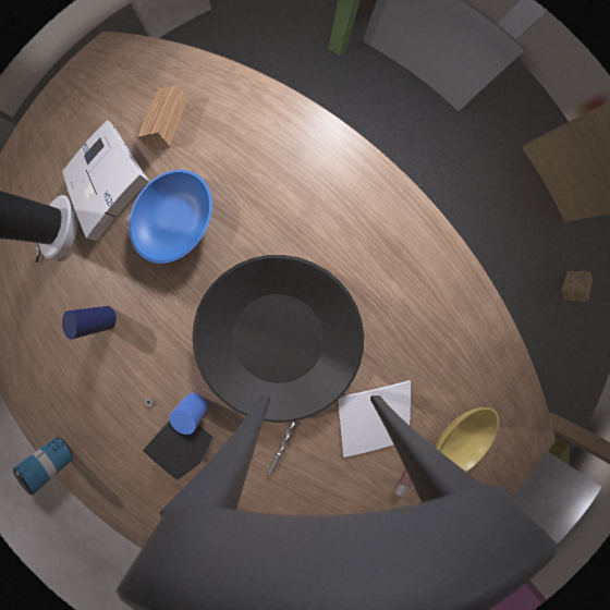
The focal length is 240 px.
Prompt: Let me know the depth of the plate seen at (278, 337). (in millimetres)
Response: 224

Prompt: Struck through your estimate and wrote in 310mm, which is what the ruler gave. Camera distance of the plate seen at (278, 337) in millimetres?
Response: 310

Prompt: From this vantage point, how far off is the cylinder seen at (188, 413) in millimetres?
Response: 260

